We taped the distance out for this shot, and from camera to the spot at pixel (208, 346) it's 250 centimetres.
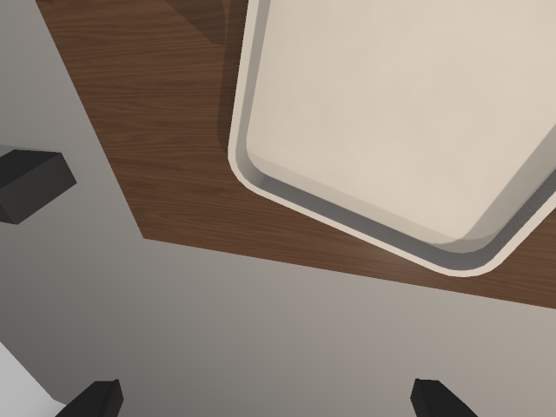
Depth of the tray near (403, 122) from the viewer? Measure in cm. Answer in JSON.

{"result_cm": 27.4}

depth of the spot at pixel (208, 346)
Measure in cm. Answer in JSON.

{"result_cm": 250}

